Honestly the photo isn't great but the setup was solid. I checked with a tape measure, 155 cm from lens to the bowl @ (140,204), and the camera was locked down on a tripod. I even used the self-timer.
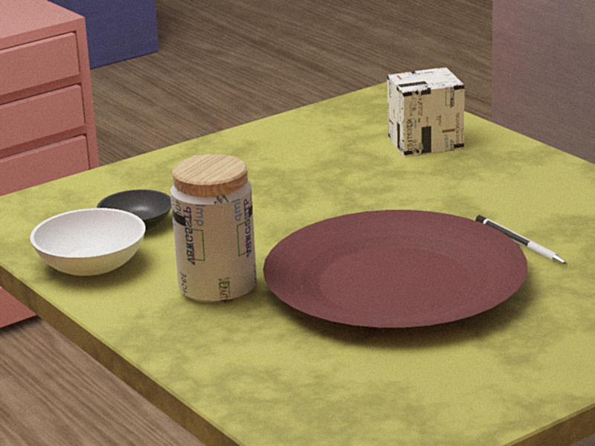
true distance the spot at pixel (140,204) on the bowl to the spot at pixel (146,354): 27 cm
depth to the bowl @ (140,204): 155 cm
